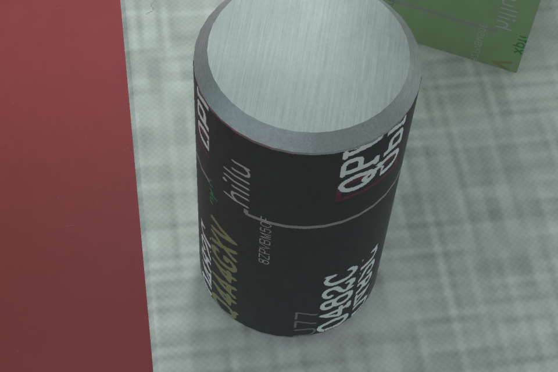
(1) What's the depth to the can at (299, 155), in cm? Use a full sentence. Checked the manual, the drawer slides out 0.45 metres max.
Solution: Seen from the camera, the can at (299, 155) lies at a depth of 31.7 centimetres.
